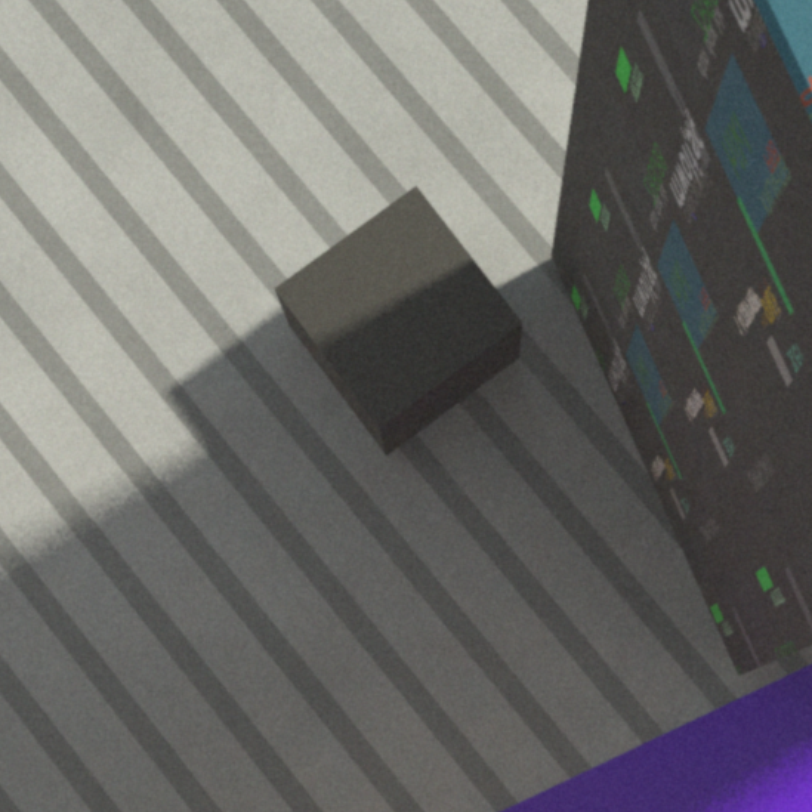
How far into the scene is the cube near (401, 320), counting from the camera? Around 310 millimeters
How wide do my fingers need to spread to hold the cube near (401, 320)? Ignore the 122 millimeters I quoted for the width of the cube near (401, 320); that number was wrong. Around 28 millimeters
